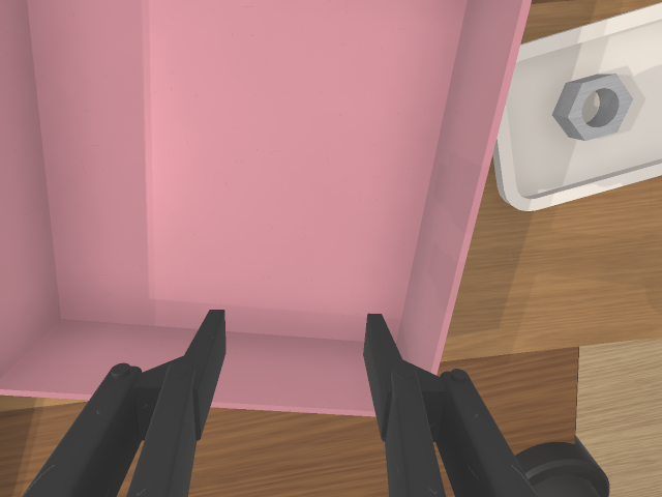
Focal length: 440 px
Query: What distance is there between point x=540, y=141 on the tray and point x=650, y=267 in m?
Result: 0.13 metres
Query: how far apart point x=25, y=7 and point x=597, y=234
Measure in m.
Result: 0.361 metres
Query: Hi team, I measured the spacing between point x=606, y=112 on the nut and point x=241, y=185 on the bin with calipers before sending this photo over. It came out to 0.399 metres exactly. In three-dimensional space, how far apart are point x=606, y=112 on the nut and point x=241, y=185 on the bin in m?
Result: 0.399 metres
